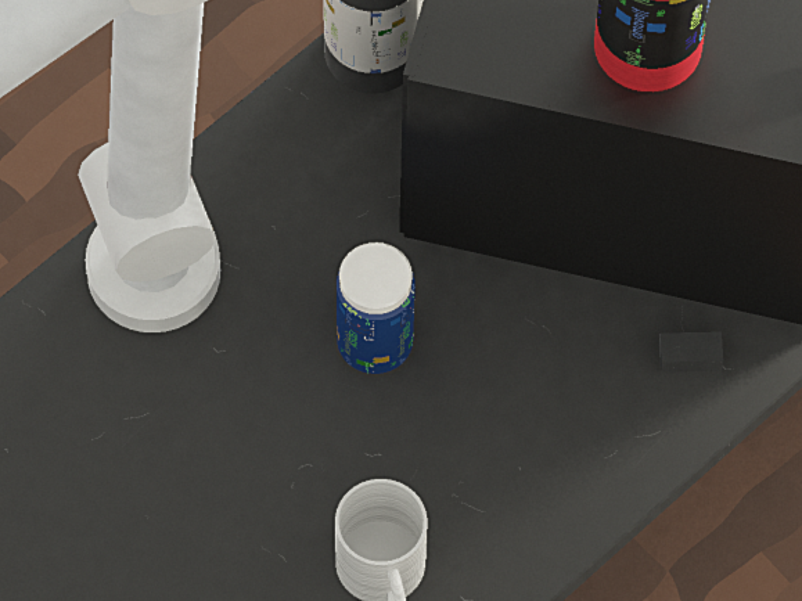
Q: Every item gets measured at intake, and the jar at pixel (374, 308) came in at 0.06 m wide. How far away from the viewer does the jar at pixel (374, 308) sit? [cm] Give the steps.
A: Physical size = 6.0 cm, as given
Opposite edges: (337, 308), (413, 308)
Size in pixels = 413 - 337 = 76 px
Focal length ≈ 3950 px
Distance from the camera = focal length × physical size / size in pixels = 3950 × 6.0 / 76 = 311.8 cm
